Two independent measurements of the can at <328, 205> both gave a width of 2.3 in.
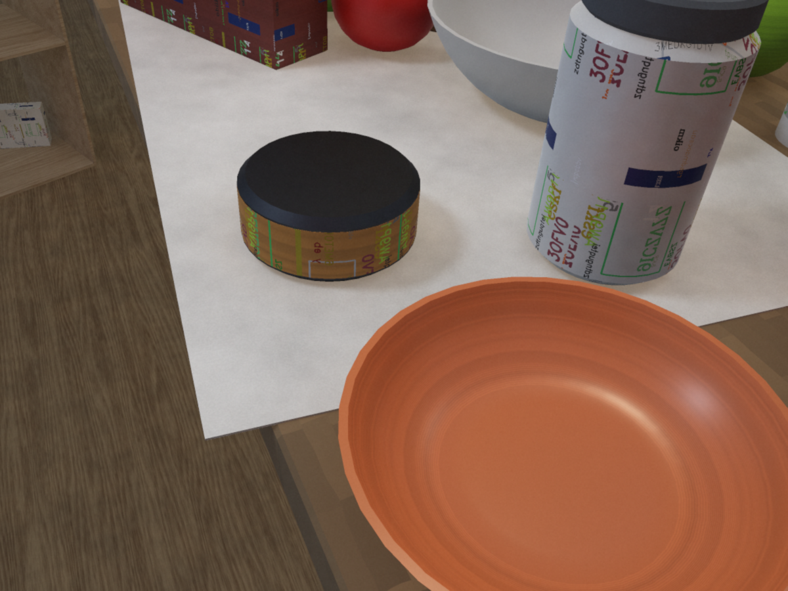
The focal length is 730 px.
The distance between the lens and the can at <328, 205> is 9.1 in.
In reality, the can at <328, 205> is 2.3 in wide.
